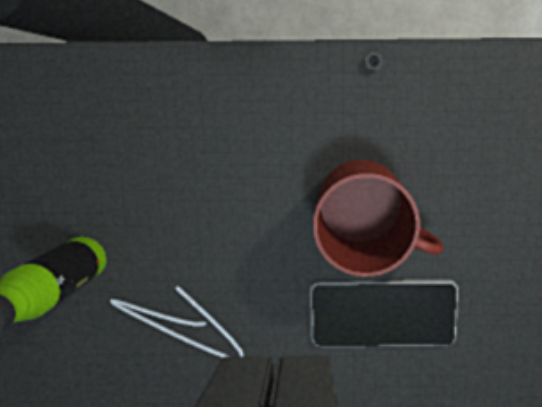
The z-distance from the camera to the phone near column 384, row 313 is 48 centimetres.
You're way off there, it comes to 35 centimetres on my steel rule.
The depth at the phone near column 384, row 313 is 35 centimetres.
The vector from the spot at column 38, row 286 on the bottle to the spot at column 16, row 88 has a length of 15 centimetres.
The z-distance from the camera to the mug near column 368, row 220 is 34 centimetres.
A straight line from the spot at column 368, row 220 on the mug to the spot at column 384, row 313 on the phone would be 8 centimetres long.
